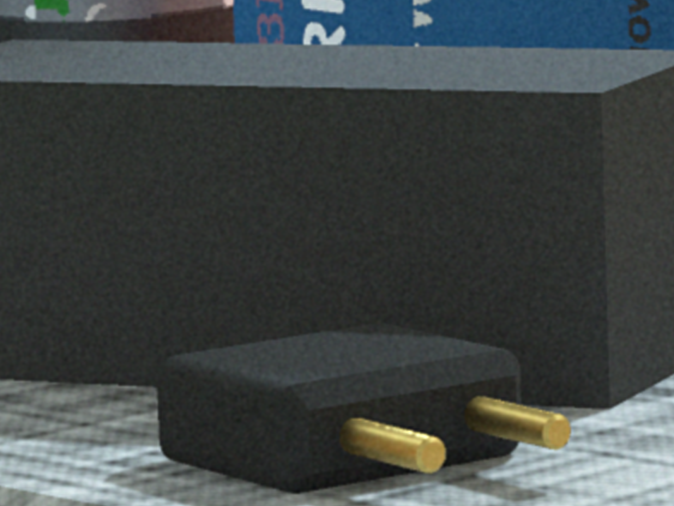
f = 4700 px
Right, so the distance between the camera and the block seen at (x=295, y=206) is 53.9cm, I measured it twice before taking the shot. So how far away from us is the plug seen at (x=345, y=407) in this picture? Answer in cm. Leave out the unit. 48.8
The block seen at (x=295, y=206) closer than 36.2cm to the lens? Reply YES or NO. NO.
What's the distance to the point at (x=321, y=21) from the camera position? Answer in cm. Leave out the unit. 72
